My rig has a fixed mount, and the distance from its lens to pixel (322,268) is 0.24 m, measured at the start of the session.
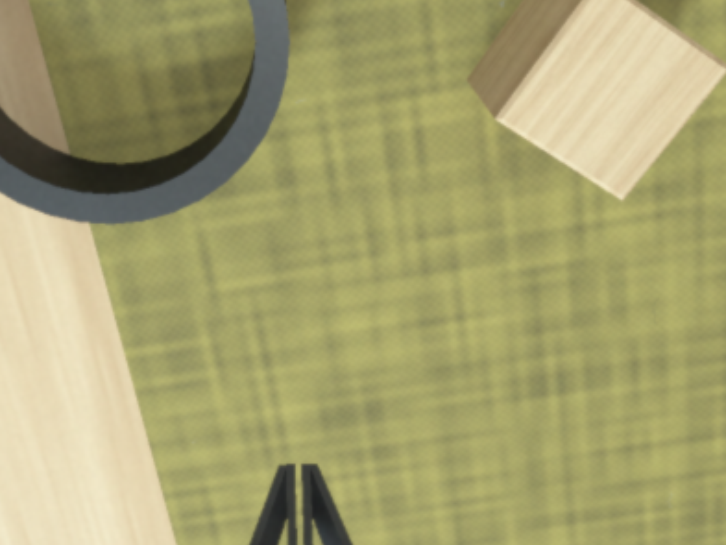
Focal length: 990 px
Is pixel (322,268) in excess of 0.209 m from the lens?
Yes.
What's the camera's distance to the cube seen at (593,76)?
0.192 m.
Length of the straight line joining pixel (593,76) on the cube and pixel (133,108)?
0.099 m.
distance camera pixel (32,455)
0.258 m.
